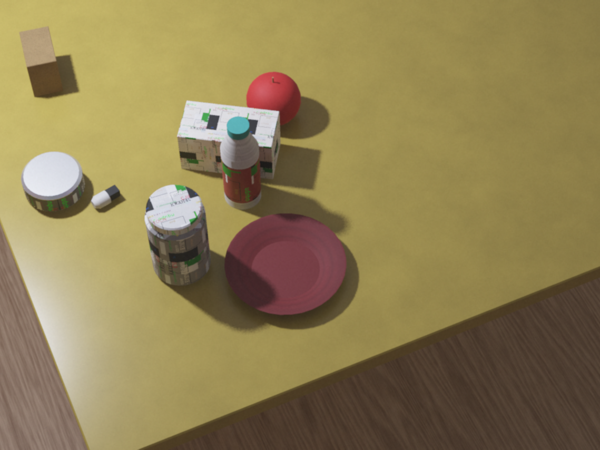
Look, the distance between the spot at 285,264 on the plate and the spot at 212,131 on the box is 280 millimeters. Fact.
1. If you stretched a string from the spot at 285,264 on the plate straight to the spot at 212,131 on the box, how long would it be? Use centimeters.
28
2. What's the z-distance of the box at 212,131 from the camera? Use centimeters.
246
